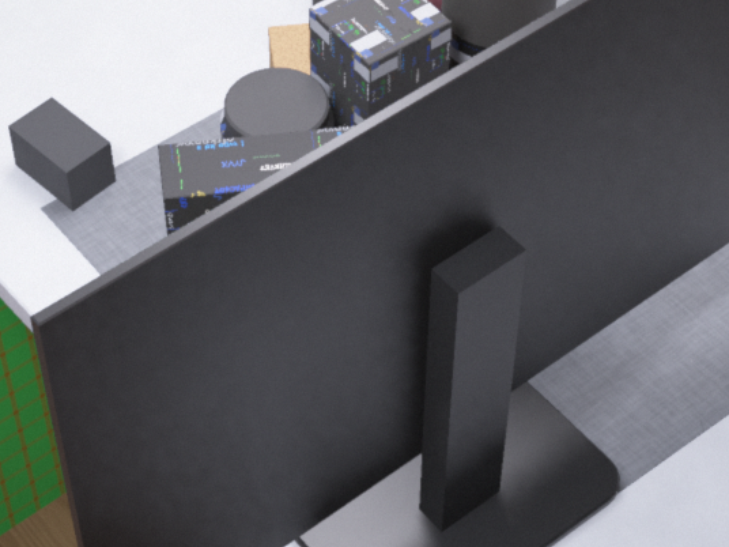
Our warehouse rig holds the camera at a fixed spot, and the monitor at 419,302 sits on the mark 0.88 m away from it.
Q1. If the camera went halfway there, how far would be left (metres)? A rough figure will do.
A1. 0.44

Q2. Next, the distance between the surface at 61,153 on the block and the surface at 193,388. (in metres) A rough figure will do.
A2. 0.38

